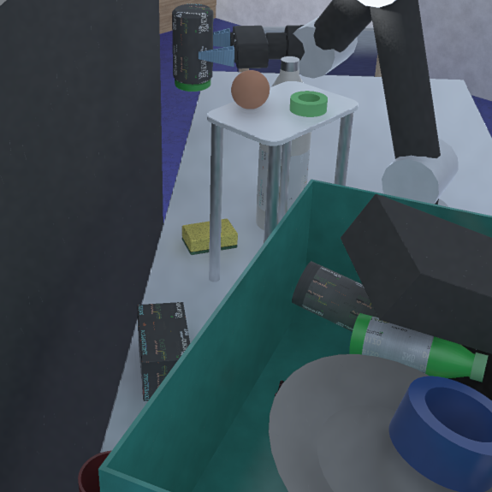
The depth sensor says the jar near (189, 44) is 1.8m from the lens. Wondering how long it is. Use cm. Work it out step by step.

Distance from the camera = 180.0 cm, as given
Edges: (192, 3), (192, 91)
Apparent size = 91 - 3 = 88 px
Focal length ≈ 810 px
True size = distance from the camera × apparent size / focal length = 180.0 × 88 / 810 = 19.6 cm
